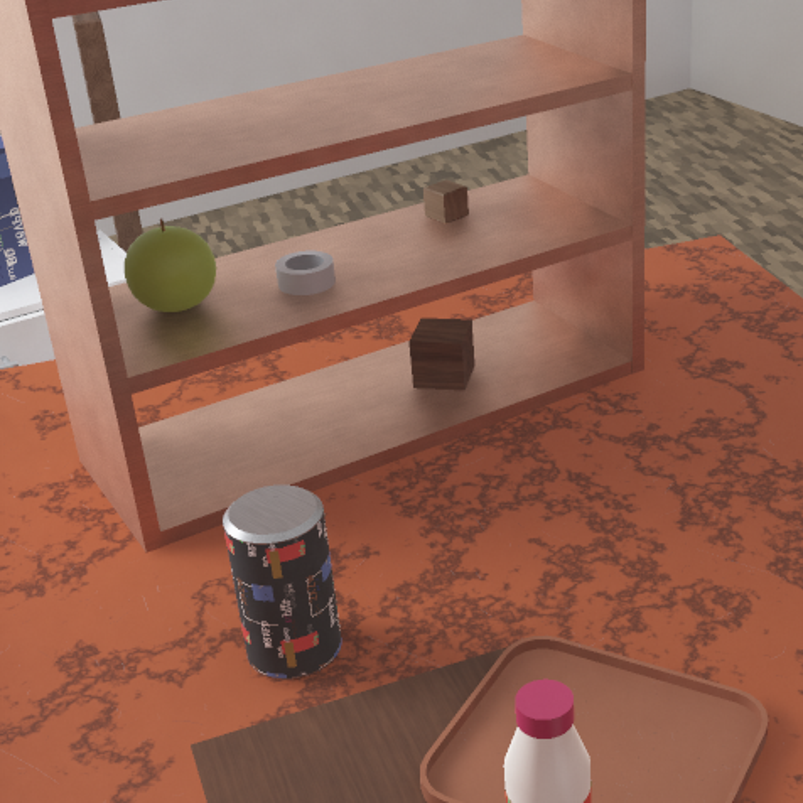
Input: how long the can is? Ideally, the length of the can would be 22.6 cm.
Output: ~13.3 cm.
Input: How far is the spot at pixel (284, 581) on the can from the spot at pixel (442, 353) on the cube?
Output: ~38.9 cm.
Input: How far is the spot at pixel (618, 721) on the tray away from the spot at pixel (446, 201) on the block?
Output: ~53.7 cm.
